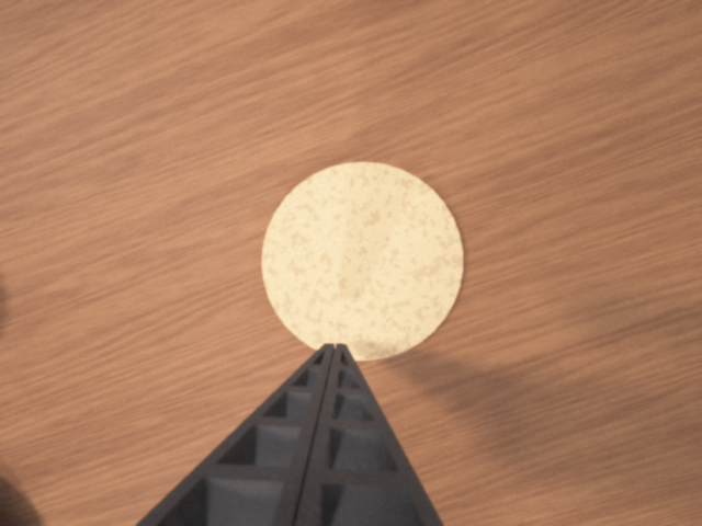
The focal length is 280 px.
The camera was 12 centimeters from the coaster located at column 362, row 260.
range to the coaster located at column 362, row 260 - 12 centimeters.
